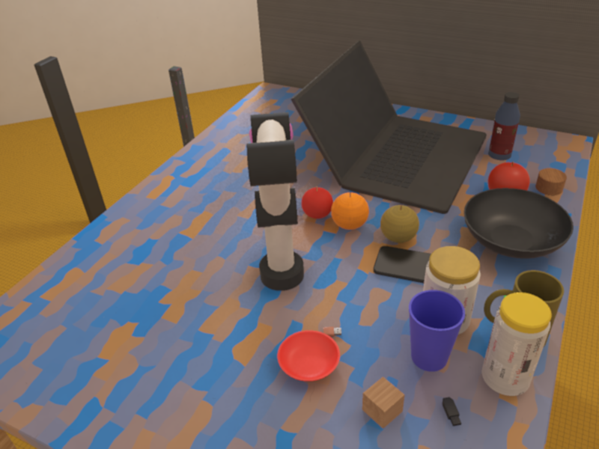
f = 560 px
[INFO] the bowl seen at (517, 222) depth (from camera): 43.2 inches.
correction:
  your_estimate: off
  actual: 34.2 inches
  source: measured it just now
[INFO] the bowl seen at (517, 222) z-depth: 34.2 inches.
